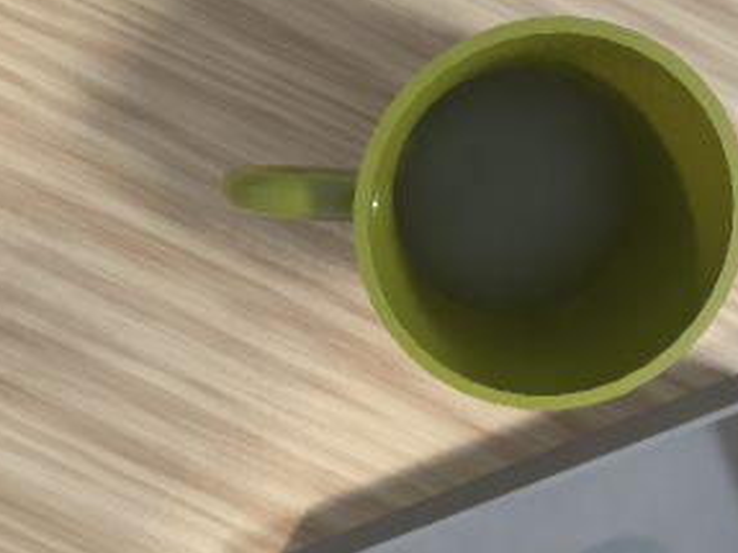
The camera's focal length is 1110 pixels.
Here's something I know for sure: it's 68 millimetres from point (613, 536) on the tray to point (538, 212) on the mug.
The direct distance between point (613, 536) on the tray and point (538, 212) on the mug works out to 68 millimetres.
